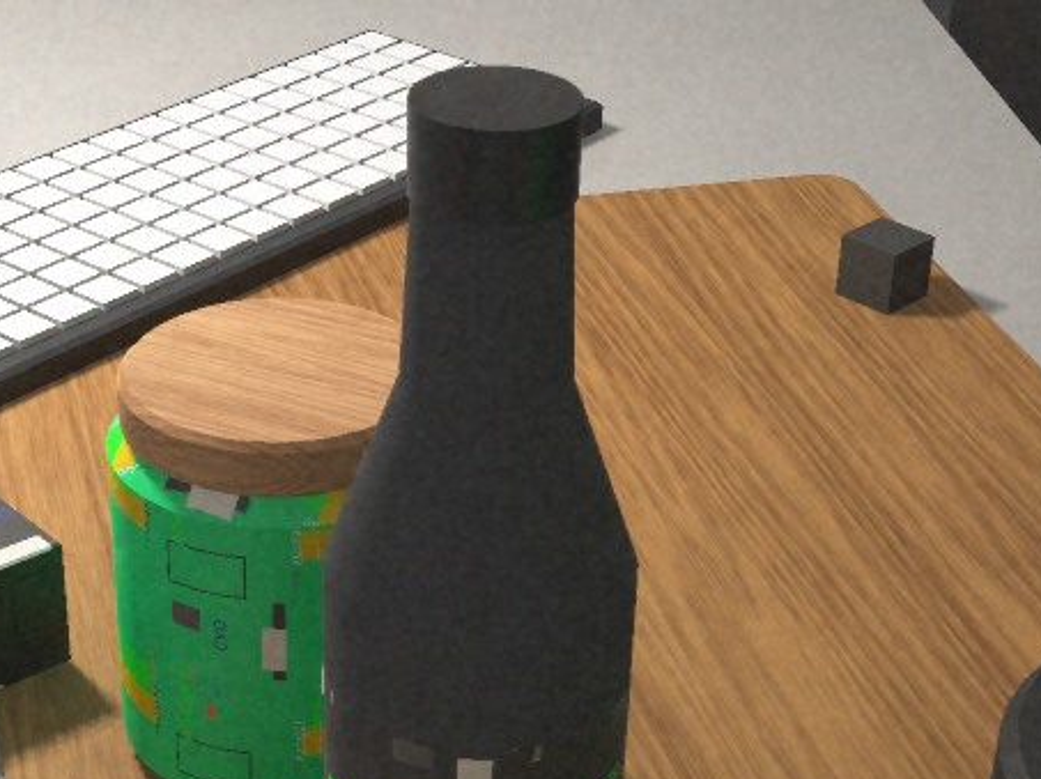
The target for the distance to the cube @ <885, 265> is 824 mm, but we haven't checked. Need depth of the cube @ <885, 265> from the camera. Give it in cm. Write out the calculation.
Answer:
Physical size ~ 3.3 cm
Opposite edges: (839, 259), (930, 271)
Size in the image = sqrt((930 - 839)**2 + (271 - 259)**2) = 92 px
Focal length ~ 2400 px
Depth = focal length * physical size / size in the image = 2400 * 3.3 / 92 = 86.1 cm
